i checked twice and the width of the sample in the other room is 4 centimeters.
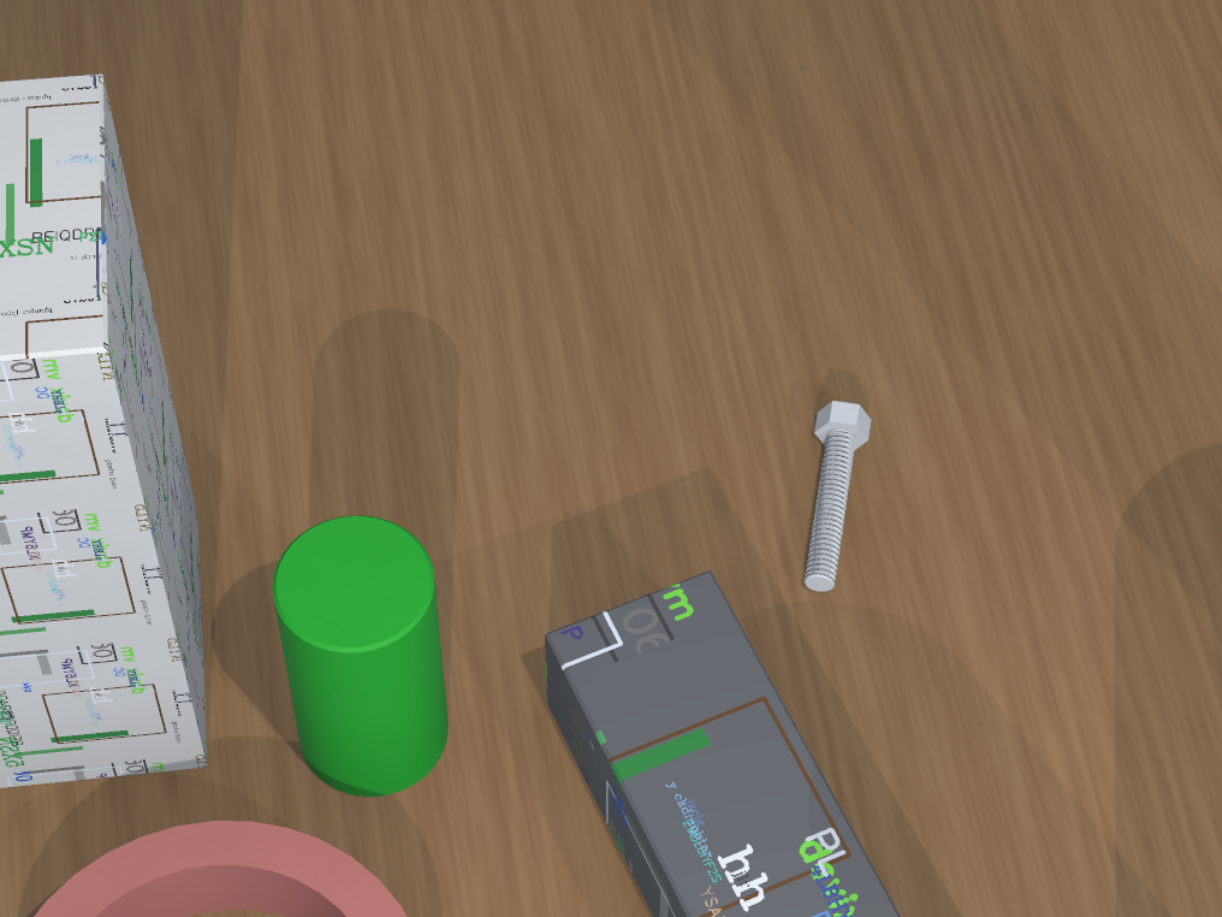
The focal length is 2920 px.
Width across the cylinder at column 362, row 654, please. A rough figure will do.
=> 4 centimeters
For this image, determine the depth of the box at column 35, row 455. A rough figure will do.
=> 60 centimeters
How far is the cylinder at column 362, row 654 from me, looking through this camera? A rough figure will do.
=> 66 centimeters
